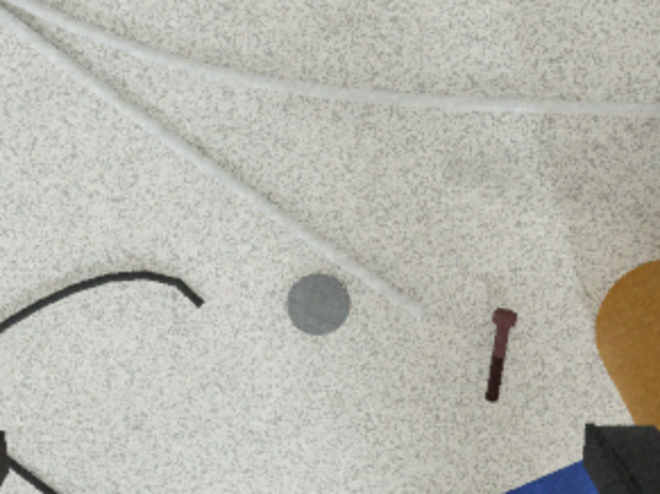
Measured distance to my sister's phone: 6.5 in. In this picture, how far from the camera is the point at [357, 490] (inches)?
Approx. 14.9 in.
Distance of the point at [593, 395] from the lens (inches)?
Approx. 14.6 in.
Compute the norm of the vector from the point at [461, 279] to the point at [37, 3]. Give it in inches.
Approx. 7 in.
